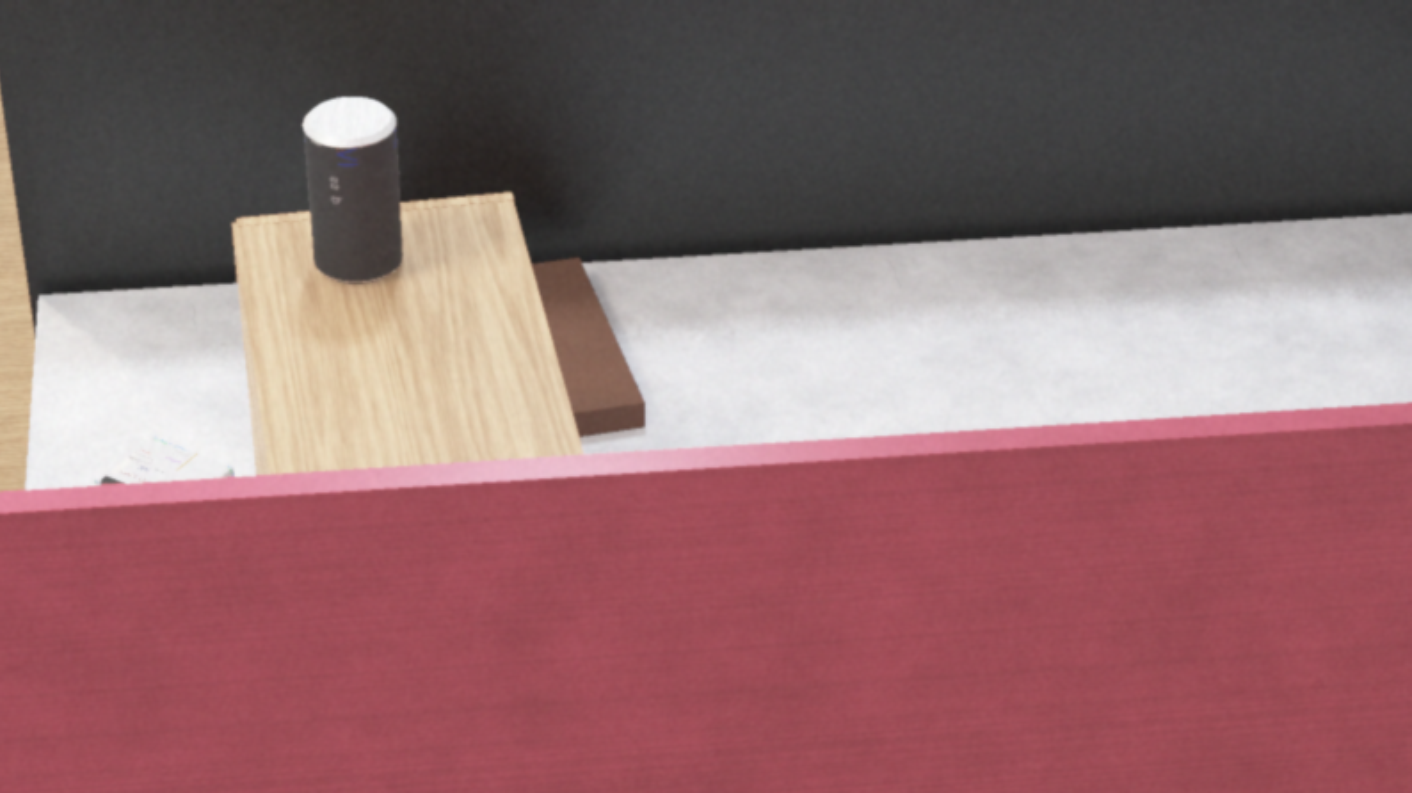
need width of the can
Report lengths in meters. 0.06 m
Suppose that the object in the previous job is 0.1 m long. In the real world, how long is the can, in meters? 0.13 m
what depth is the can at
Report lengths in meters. 2.3 m
